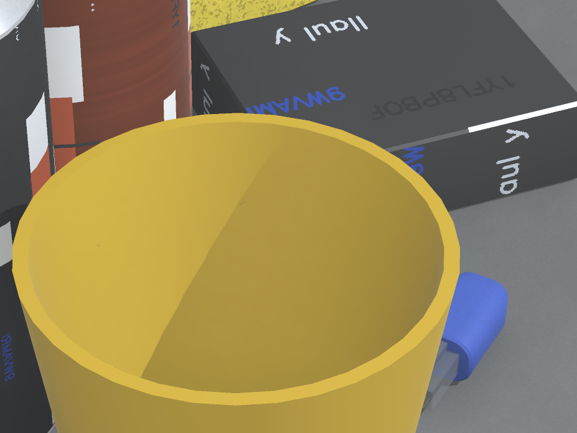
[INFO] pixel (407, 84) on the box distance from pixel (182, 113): 6 cm
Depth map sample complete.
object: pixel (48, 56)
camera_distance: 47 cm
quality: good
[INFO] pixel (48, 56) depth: 47 cm
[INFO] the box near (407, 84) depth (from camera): 53 cm
